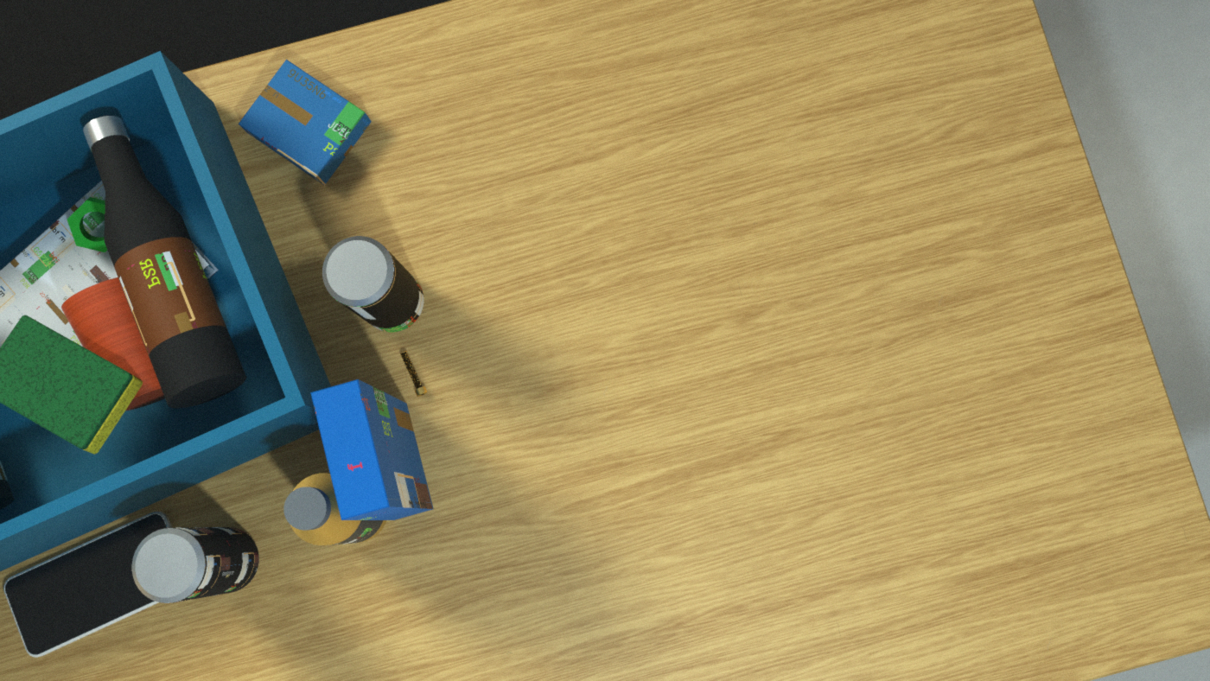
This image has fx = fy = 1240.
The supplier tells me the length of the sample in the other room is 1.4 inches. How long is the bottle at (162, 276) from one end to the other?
approximately 9.3 inches
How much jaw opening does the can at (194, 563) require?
approximately 2 inches
